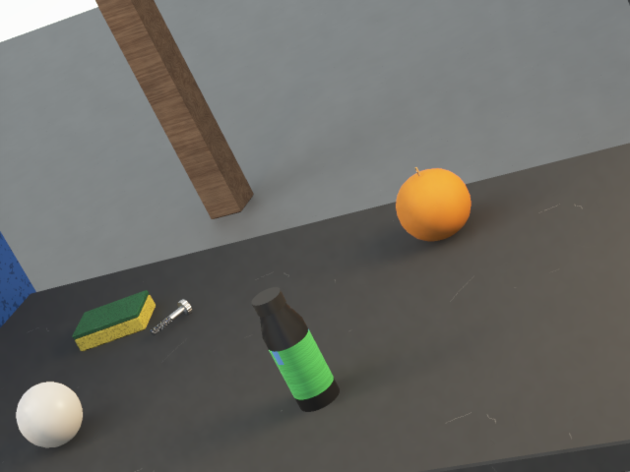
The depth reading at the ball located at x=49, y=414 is 5 ft.
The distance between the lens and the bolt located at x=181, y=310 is 6 ft.
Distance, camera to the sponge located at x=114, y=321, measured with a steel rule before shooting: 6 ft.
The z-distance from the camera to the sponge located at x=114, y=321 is 6 ft.
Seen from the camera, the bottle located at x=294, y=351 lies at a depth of 5 ft.
